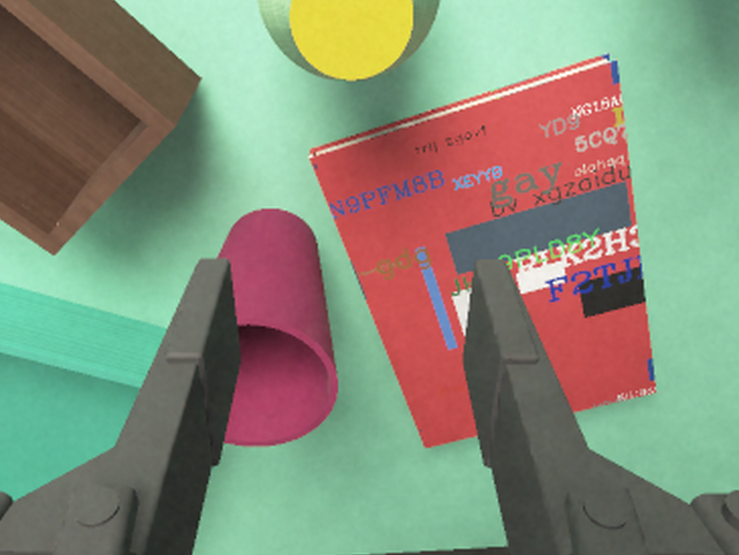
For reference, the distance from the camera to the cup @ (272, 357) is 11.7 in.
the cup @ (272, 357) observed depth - 11.7 in
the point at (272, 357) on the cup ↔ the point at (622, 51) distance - 8 in
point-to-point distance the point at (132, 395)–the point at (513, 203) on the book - 9.3 in
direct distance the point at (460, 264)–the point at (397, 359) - 2.6 in
